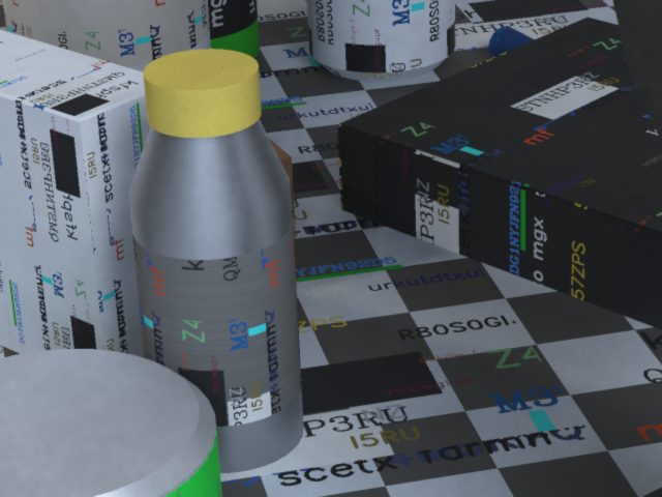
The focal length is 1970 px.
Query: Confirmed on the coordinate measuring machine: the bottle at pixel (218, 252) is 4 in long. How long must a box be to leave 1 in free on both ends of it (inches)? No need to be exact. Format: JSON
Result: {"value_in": 6}
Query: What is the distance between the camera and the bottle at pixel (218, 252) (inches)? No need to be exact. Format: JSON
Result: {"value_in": 18}
